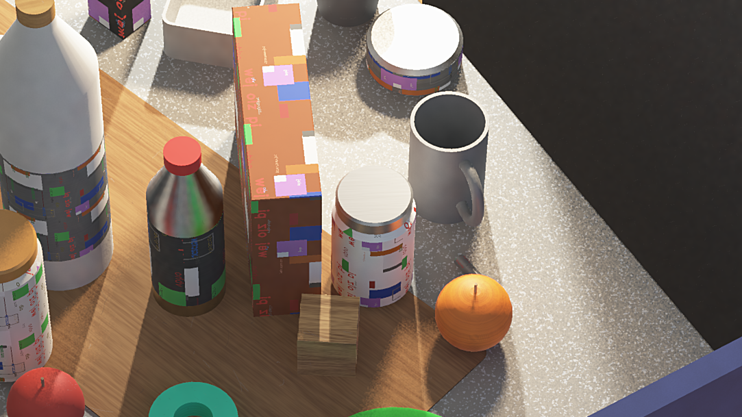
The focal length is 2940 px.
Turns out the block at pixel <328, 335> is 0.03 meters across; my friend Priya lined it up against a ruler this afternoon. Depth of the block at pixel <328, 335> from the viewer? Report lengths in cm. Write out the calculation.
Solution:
Real size = 3.0 cm (as stated)
Endpoints: (298, 333), (357, 337)
Apparent size = √((357 − 298)² + (337 − 333)²) = 59 px
Distance = focal length × real size ÷ apparent size = 2940 × 3.0 ÷ 59 = 149.5 cm
